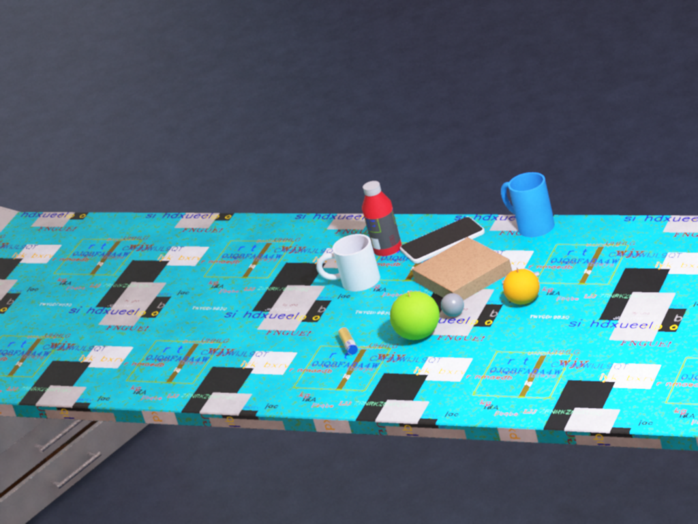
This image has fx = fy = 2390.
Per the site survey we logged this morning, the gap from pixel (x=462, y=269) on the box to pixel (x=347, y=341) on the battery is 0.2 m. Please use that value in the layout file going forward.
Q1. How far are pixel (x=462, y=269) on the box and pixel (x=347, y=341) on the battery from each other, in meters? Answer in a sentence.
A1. From pixel (x=462, y=269) on the box to pixel (x=347, y=341) on the battery it is 0.2 m.

